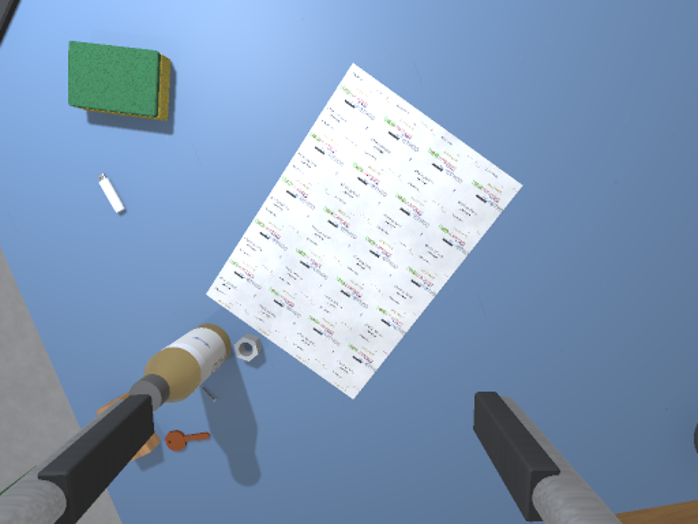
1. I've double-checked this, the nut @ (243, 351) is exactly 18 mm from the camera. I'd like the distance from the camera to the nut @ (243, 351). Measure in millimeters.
I think there's been a mix-up: it looks like 434 mm, not 18 mm.
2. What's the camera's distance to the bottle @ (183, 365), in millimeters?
~354 mm
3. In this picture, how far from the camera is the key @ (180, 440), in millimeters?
~466 mm
